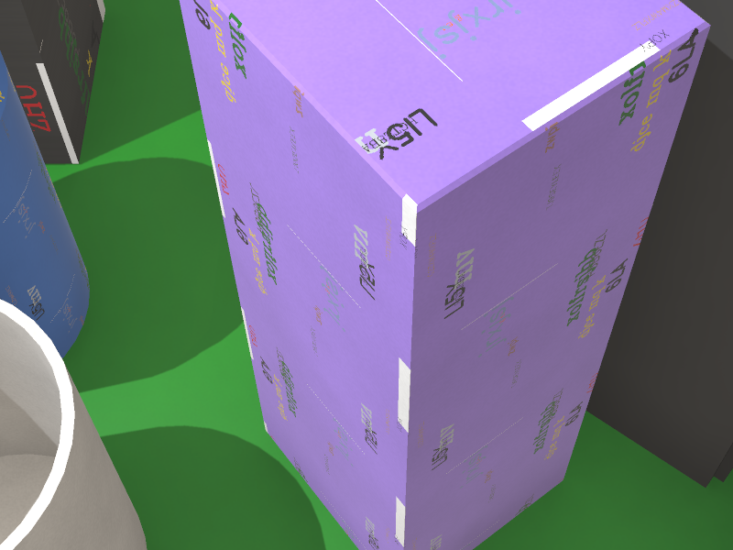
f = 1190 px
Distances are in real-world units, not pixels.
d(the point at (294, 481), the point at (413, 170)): 0.21 m
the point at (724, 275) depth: 0.296 m
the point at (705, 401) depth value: 0.342 m
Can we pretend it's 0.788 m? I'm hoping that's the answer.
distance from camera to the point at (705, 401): 0.342 m
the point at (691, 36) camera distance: 0.205 m
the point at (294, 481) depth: 0.381 m
